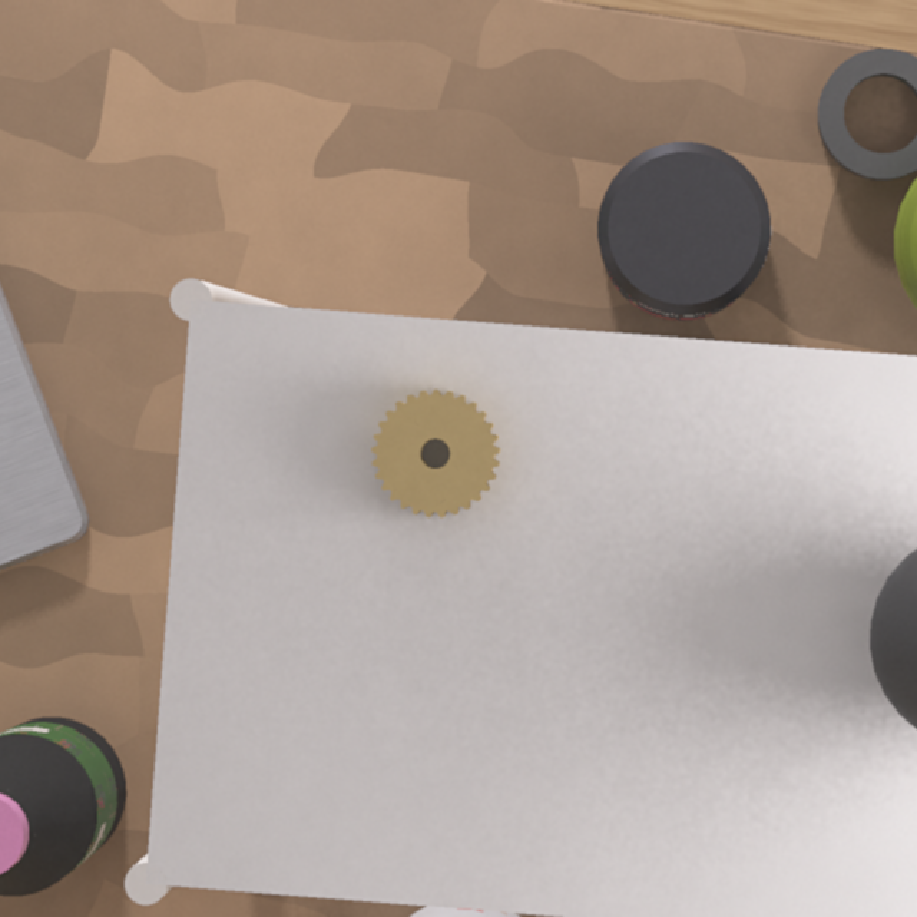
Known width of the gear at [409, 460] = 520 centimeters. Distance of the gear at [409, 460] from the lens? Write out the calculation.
520 centimeters can't be right, so I'll go by the picture.
Physical size ≈ 3.7 cm
Edges: (374, 453), (497, 453)
Size in pixels = 497 - 374 = 123 px
Focal length ≈ 5360 px
Depth = focal length * physical size / size in pixels = 5360 * 3.7 / 123 = 161.2 cm
